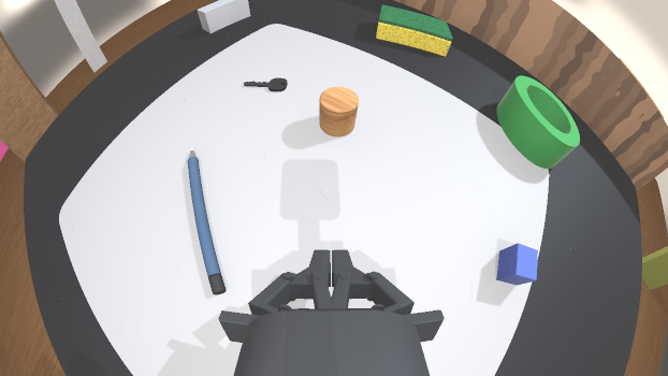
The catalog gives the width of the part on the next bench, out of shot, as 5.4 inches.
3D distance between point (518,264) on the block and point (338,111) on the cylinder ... 7 inches
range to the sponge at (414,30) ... 11 inches
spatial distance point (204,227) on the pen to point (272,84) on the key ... 6 inches
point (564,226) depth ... 7 inches
